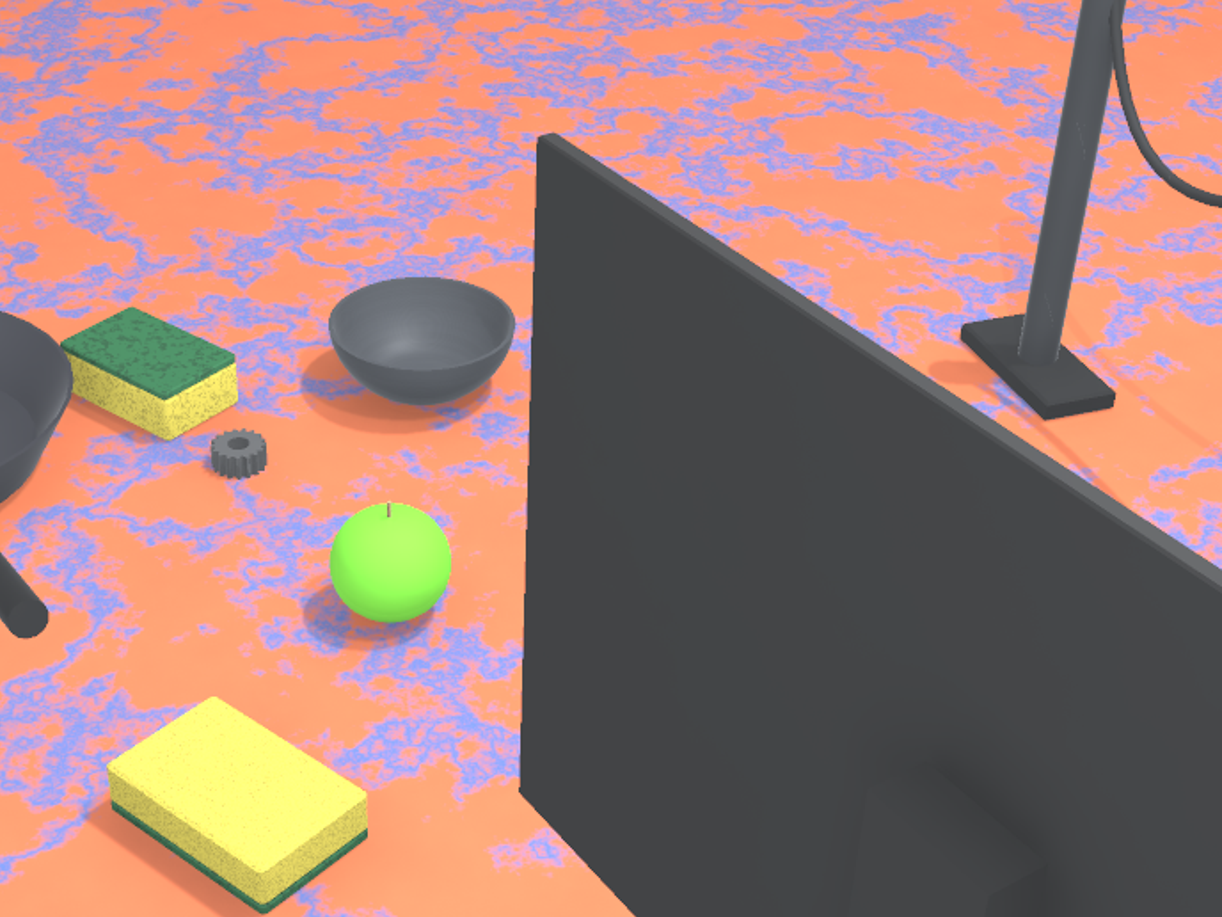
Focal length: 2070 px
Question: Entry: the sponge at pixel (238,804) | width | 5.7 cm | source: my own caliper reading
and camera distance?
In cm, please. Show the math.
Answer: True span: about 5.7 cm (your figure)
Opposite edges: (192, 864), (281, 737)
Span in pixels = sqrt((281 - 192)^2 + (864 - 737)^2) = 155 px
Distance = focal length * true span / span in pixels = 2070 * 5.7 / 155 = 76.1 cm
